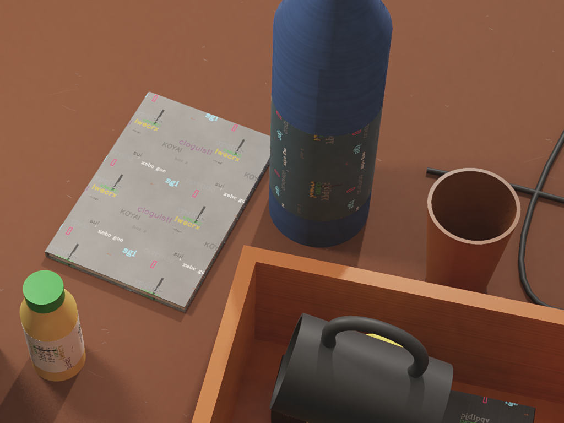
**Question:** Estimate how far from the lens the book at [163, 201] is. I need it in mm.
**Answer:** 1211 mm

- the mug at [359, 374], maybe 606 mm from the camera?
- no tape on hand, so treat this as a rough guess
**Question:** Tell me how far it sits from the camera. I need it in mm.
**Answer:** 955 mm

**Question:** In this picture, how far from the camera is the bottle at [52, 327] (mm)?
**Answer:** 1056 mm

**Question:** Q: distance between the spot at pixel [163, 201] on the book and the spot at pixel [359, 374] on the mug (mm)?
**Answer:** 322 mm

